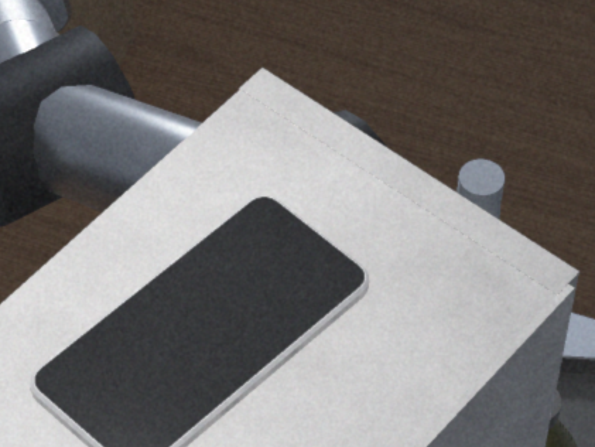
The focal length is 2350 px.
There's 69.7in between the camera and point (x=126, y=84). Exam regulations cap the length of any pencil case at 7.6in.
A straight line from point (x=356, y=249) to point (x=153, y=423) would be 5.9in long.
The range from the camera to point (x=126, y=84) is 69.7in.
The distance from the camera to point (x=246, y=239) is 47in.
